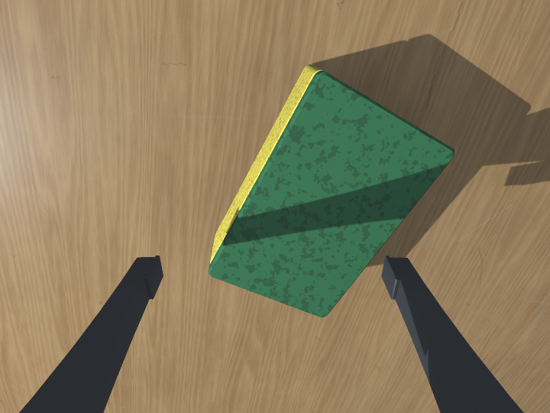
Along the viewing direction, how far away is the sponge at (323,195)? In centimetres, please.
14

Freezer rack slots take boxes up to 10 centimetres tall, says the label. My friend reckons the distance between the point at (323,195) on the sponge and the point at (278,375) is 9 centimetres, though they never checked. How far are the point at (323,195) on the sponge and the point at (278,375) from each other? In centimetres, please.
17

